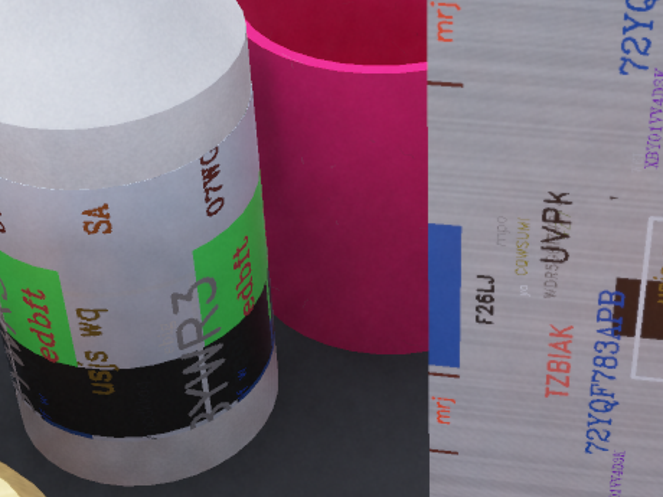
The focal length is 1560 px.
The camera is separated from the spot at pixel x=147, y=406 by 341 millimeters.
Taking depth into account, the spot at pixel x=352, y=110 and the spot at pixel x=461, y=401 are 125 millimeters apart.
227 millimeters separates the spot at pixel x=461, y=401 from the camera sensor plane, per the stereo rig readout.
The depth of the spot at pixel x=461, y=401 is 227 millimeters.
